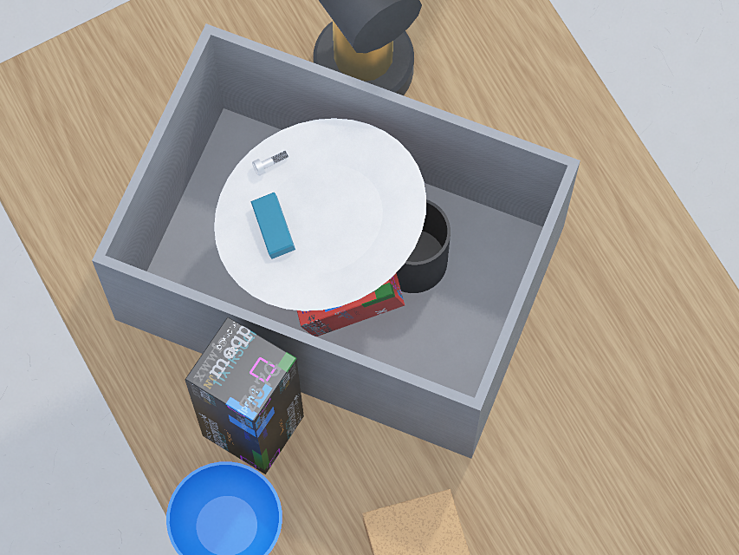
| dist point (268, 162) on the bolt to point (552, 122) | 1.1 feet |
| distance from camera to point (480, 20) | 6.7 feet |
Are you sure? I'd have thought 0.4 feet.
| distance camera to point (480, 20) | 6.7 feet |
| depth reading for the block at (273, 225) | 6 feet |
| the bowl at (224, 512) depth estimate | 6.1 feet |
